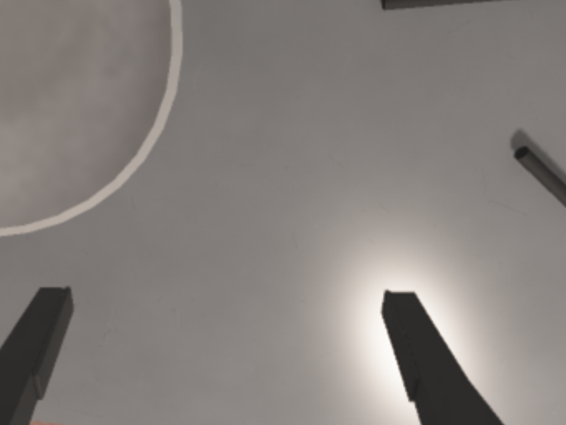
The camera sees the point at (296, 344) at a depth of 29.1 centimeters.
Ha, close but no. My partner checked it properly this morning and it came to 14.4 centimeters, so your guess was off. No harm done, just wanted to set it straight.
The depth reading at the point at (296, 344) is 14.4 centimeters.
